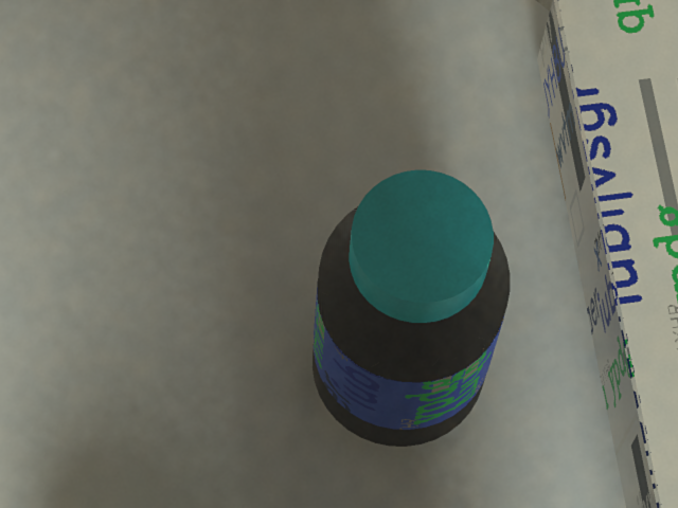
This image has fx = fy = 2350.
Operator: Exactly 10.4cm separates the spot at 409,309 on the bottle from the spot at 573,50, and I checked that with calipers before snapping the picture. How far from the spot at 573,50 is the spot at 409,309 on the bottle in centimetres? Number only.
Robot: 10.4
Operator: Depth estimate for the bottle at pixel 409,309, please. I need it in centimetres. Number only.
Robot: 49.5
